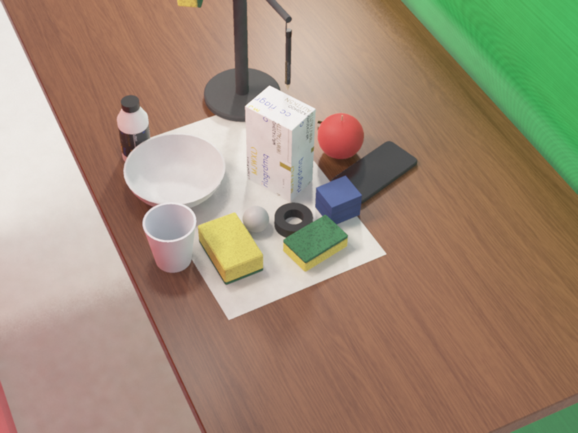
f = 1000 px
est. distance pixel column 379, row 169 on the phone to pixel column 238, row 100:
0.29 meters
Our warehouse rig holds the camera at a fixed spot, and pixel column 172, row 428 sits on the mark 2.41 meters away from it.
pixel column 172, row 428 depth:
2.41 meters
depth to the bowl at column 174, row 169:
1.69 meters
